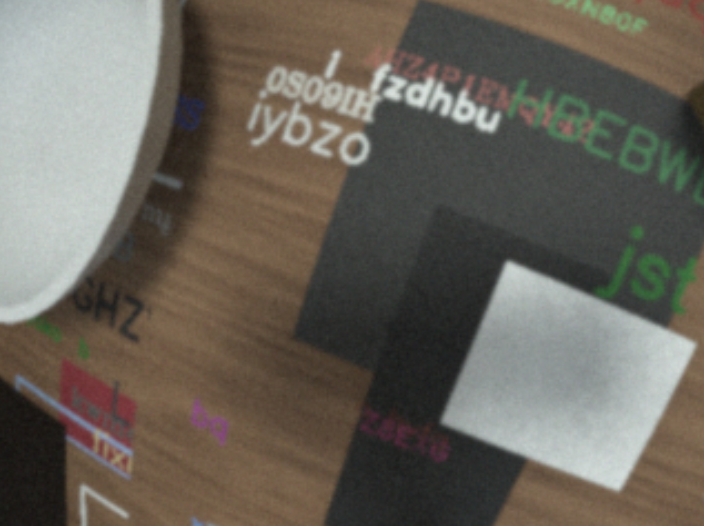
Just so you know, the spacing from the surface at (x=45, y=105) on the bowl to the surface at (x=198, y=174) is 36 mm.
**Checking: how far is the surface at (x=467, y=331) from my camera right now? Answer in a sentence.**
It's 64 mm away.

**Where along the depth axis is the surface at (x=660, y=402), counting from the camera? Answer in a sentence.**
The depth is 57 mm.

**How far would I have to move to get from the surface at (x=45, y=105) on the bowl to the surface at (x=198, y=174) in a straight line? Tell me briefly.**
From what you told me, 36 mm.

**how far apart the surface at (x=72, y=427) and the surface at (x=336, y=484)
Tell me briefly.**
54 mm

